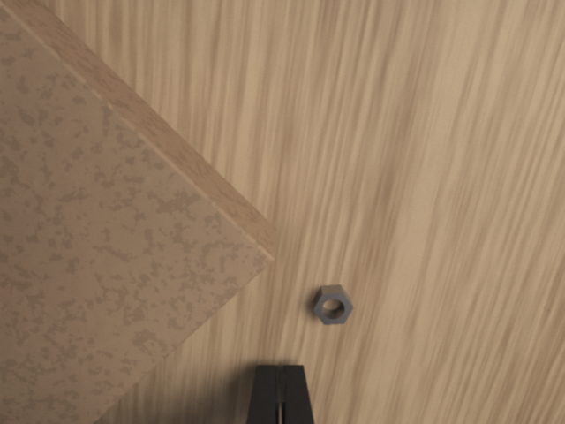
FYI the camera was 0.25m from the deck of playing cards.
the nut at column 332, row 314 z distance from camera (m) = 0.15
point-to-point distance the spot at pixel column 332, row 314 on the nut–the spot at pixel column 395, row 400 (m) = 0.05
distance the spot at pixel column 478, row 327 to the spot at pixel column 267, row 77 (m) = 0.12
